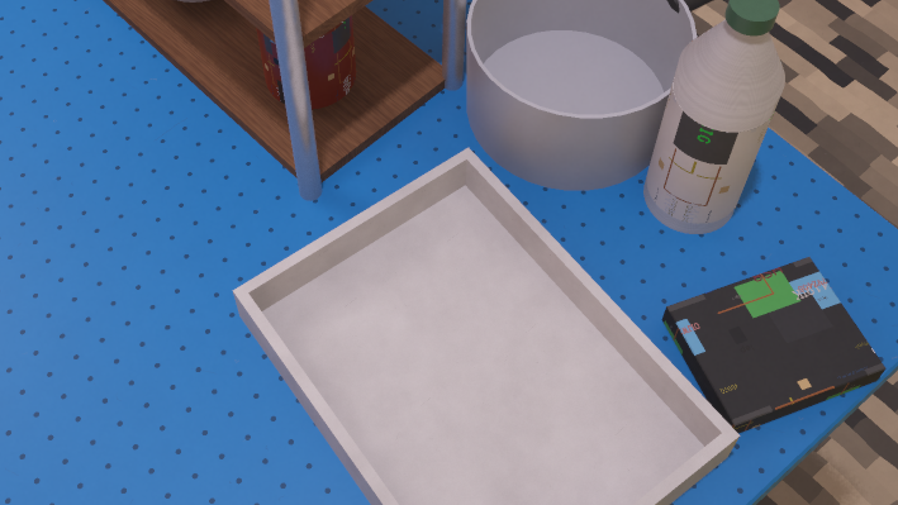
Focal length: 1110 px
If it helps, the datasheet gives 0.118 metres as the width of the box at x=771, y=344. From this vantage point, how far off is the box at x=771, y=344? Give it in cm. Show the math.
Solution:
True span = 11.8 cm (given)
Edges: (693, 373), (848, 314)
Span in the image = sqrt((848 - 693)^2 + (373 - 314)^2) = 166 px
Distance from the camera = focal length * true span / span in the image = 1110 * 11.8 / 166 = 78.9 cm
